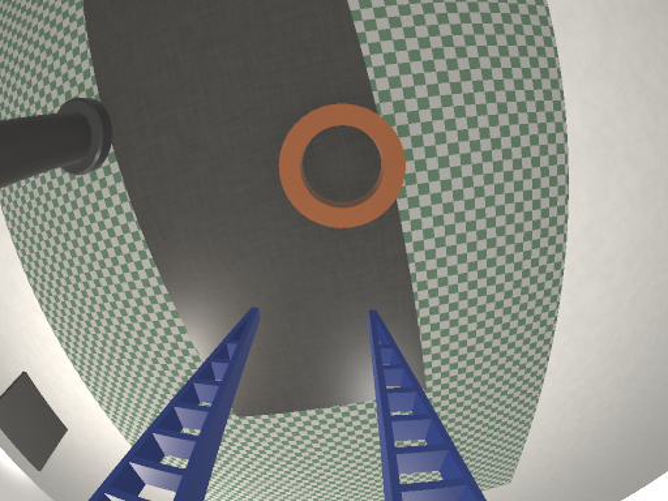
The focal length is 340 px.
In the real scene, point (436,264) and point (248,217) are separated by 0.21 m, point to point.
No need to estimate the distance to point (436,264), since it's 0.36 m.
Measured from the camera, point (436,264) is 0.36 m away.
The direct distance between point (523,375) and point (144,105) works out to 0.61 m.
